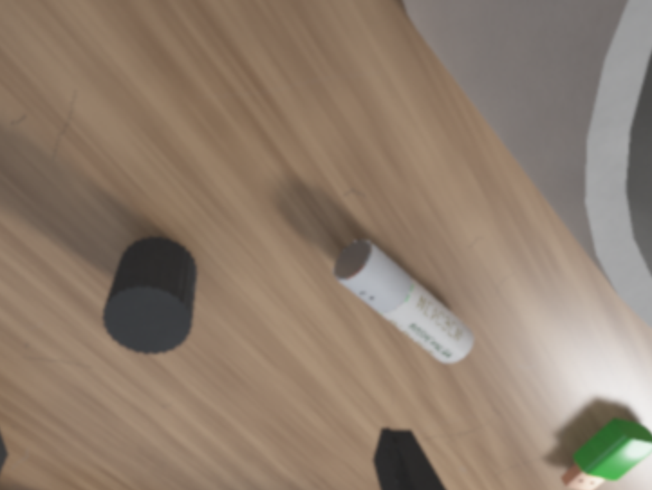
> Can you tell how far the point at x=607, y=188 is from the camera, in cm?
4.6 cm
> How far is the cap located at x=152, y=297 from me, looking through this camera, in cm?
12.5 cm
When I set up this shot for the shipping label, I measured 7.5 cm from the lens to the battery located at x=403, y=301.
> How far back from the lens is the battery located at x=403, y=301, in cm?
7.5 cm
